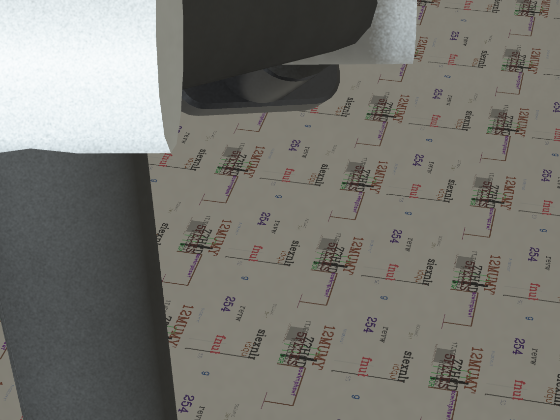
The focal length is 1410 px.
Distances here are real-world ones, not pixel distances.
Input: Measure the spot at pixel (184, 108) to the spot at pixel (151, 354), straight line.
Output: about 38.7 cm
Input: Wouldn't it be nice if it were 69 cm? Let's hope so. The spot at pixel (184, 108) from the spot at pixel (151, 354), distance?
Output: about 38.7 cm
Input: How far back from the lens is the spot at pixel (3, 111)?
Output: about 36 cm
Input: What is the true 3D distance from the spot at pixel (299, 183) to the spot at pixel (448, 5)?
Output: about 74.4 cm
